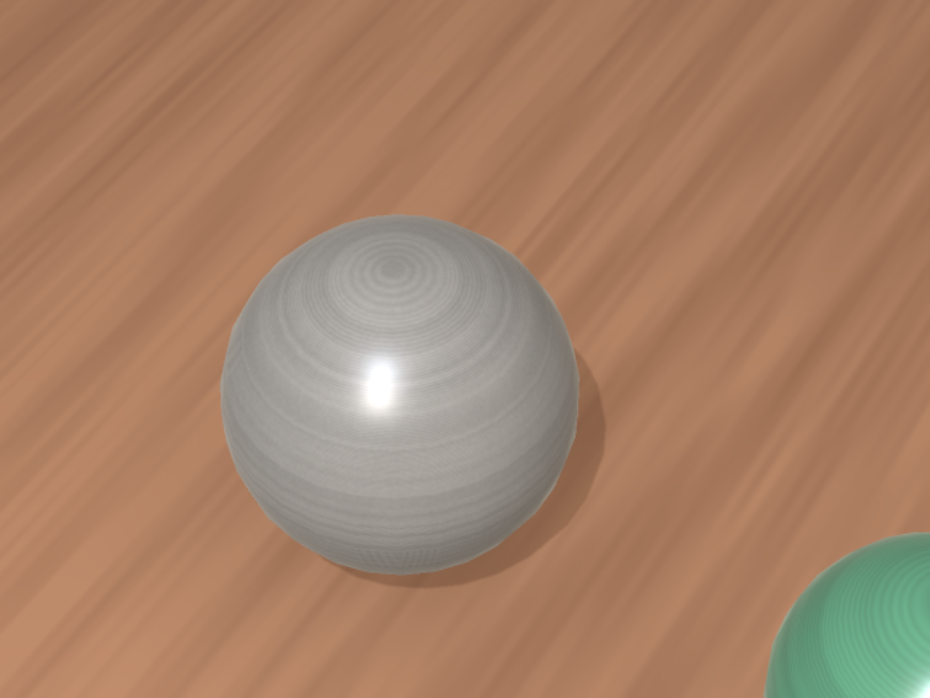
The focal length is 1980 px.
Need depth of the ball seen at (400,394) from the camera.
about 33.6 centimetres

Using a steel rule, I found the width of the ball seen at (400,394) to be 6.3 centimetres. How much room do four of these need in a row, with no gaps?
25.2 centimetres

